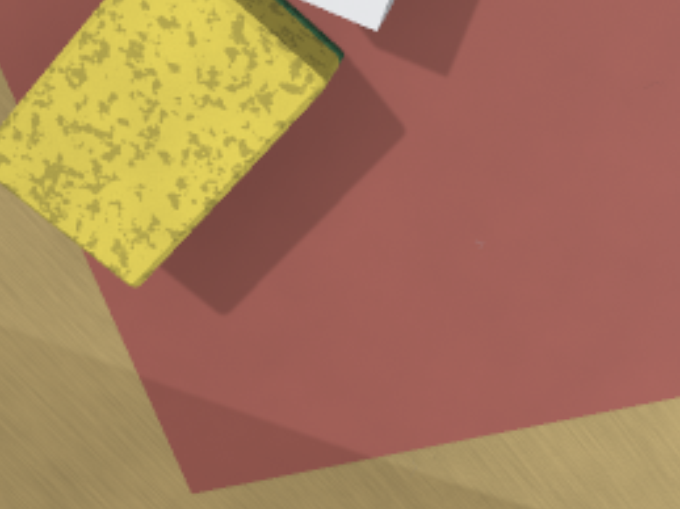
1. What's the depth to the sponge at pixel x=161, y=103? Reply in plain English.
Looks like 36.2 cm.
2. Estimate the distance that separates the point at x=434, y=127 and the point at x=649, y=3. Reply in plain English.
My estimate is 7.6 cm.
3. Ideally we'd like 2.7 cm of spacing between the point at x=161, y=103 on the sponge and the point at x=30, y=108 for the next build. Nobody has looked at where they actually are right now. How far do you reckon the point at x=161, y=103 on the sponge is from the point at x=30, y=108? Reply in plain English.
Close to 3.8 cm.
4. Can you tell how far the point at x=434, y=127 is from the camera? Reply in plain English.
Maybe 38.4 cm.
